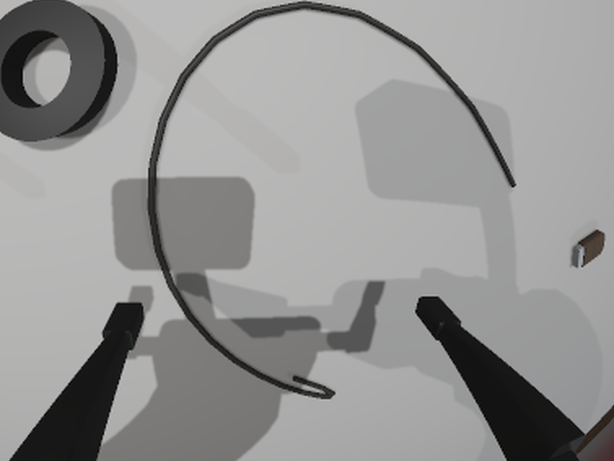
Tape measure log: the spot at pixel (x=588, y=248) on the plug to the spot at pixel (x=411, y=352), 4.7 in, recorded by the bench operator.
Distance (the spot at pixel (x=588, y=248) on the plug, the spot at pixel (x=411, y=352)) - 4.7 in
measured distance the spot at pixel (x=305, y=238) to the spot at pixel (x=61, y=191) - 3.3 in
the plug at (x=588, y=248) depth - 6.2 in
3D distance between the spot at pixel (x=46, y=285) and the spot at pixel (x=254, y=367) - 3.5 in
